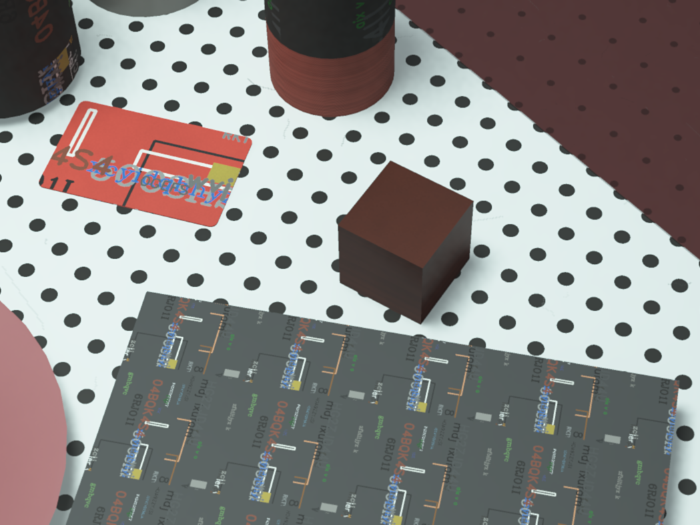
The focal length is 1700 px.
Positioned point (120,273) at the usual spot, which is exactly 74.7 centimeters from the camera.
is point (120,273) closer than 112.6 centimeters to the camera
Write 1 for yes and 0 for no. 1
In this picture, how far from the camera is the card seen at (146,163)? The depth is 78.2 centimeters.
